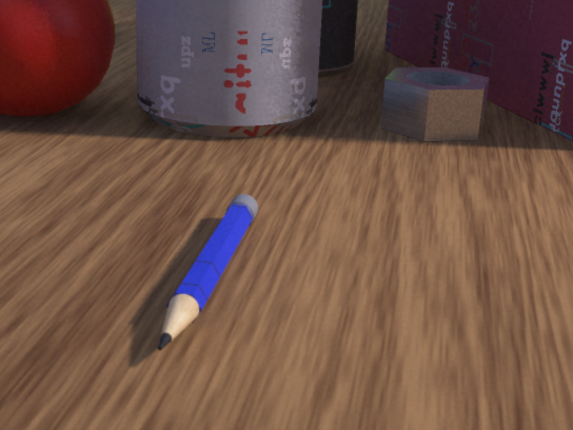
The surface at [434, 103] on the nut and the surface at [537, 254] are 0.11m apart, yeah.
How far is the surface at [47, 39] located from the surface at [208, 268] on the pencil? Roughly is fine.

About 0.15m.

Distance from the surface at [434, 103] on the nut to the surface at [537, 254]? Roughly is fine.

0.11m.

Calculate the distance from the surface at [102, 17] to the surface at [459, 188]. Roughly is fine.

About 0.15m.

